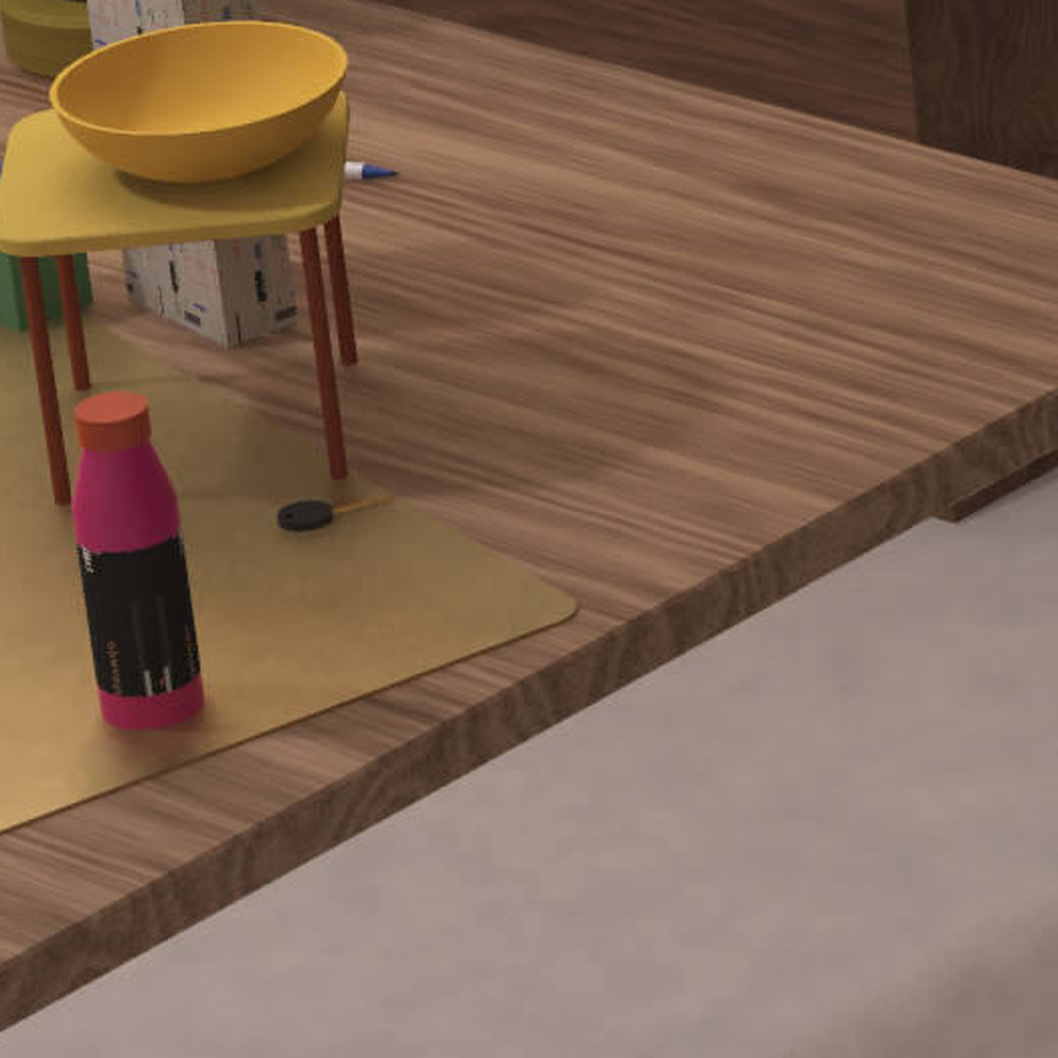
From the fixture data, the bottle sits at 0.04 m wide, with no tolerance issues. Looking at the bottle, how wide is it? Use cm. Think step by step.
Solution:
Actual size = 4.0 cm (from the question)
No estimate is needed, so the answer is 4.0 cm.
